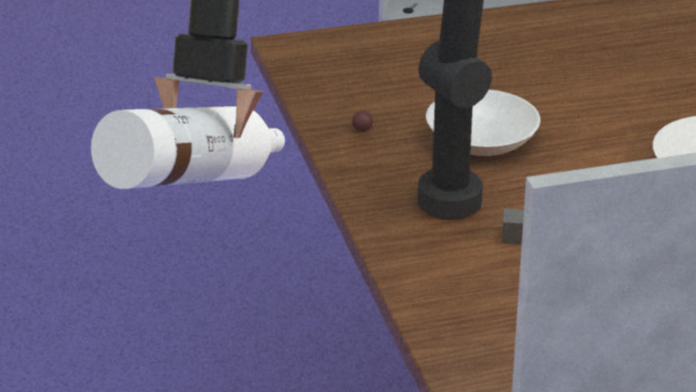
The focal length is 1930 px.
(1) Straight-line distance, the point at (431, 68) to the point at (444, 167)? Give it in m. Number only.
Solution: 0.14
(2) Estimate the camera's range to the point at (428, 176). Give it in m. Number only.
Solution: 2.56
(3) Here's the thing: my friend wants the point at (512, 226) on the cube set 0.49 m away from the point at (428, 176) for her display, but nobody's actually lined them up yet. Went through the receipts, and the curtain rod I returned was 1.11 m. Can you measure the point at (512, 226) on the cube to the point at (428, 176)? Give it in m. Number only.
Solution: 0.15
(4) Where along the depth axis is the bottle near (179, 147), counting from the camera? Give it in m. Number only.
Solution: 2.17
